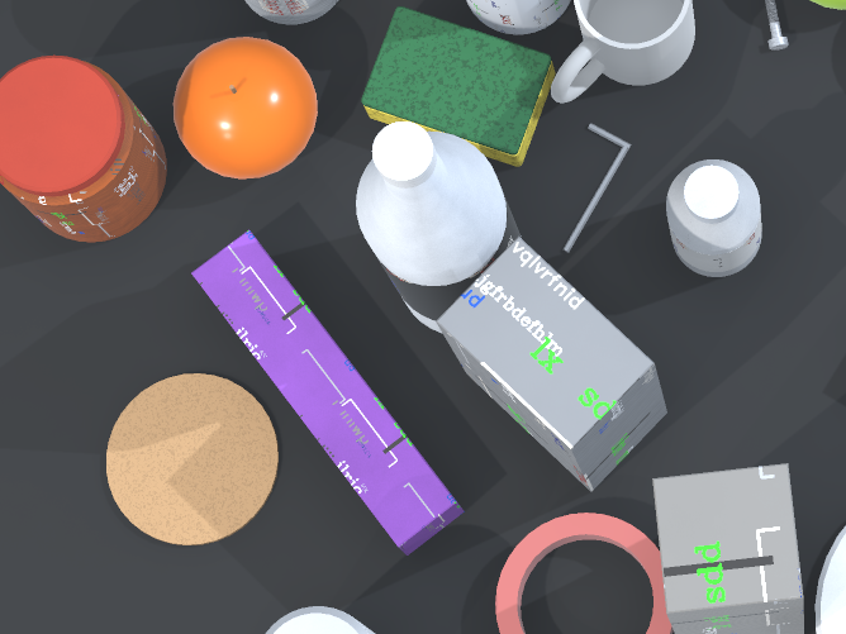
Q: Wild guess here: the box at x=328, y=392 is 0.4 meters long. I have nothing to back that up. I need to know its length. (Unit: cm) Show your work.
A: Distance from the camera ≈ 188.2 cm
Endpoints: (220, 250), (434, 533)
Size in pixels = √((434 - 220)² + (533 - 250)²) = 355 px
Focal length ≈ 3360 px
Actual size = distance from the camera × size in pixels / focal length = 188.2 × 355 / 3360 = 19.9 cm
